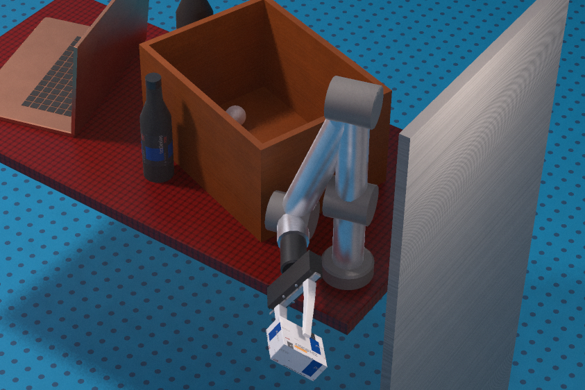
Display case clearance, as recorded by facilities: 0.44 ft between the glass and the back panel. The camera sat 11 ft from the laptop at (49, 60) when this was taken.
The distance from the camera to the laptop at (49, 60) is 11 ft.
